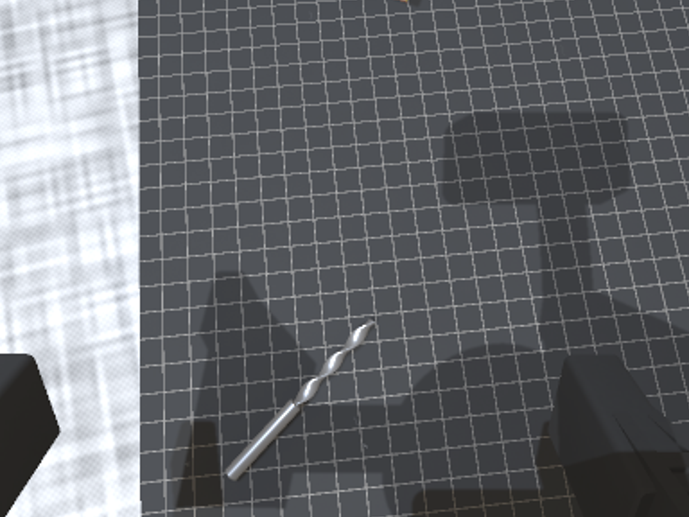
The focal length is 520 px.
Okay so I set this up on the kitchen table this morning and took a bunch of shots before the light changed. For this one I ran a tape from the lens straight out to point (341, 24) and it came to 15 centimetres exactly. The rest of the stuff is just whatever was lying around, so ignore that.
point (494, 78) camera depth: 14 centimetres
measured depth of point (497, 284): 13 centimetres
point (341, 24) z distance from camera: 15 centimetres
